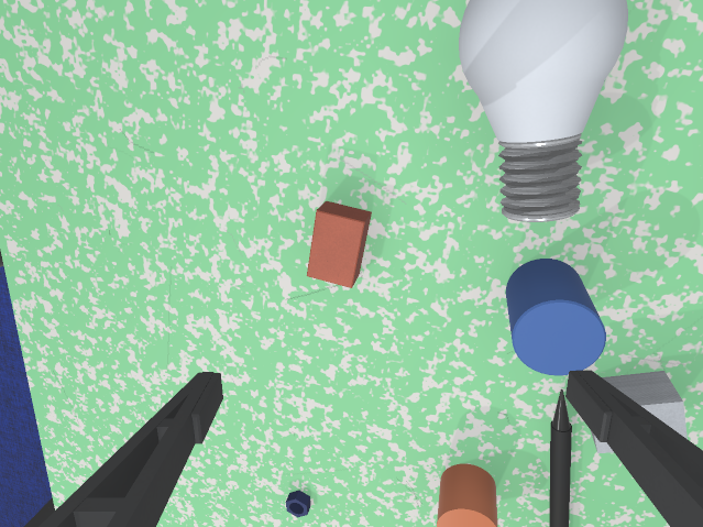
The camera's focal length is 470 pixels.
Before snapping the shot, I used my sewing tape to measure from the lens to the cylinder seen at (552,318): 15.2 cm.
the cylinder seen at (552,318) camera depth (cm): 15.2
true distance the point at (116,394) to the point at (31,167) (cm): 12.8
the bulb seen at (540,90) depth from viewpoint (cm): 12.5
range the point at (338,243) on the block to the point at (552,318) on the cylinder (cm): 8.1
